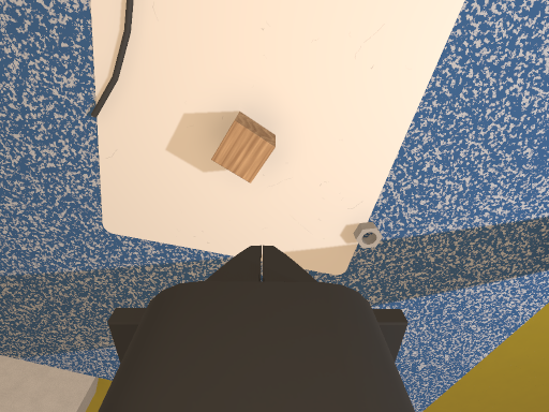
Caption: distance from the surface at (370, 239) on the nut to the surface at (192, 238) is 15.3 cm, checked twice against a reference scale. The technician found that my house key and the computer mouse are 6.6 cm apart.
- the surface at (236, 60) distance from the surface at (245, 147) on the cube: 5.8 cm
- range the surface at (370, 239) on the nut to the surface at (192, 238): 15.3 cm
